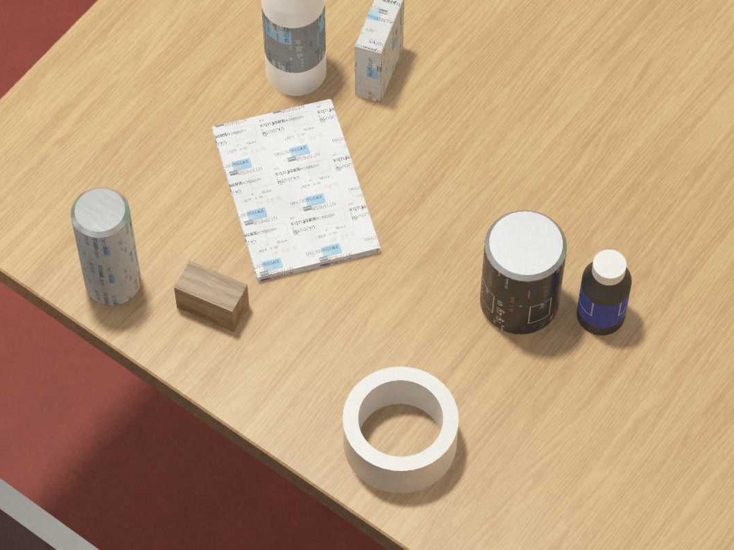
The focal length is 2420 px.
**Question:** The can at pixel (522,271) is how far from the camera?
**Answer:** I'd say 2.15 m.

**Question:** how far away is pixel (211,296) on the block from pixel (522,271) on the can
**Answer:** Estimated: 0.29 m.

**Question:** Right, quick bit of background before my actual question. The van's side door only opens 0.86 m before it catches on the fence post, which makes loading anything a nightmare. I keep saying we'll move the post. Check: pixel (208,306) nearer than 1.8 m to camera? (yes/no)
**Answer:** No

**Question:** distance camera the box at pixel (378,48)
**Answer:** I'd estimate 2.3 m.

